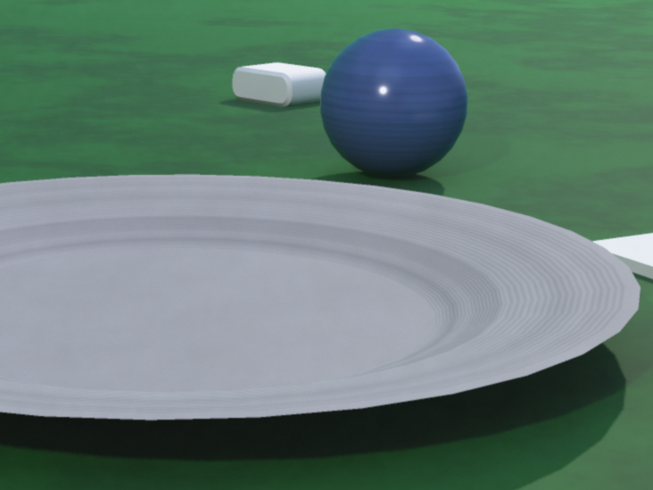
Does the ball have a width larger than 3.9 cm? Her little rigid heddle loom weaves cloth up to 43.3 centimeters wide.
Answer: Yes
